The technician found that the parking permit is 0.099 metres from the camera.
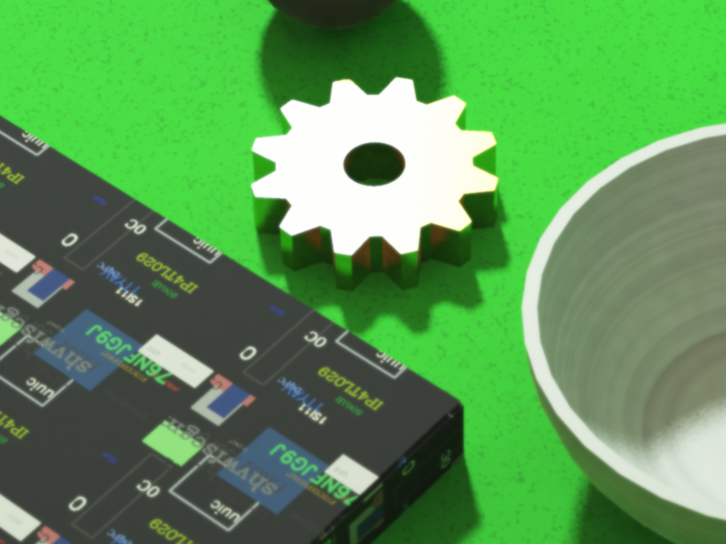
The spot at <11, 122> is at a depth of 0.772 metres.
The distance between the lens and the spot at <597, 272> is 0.703 metres.
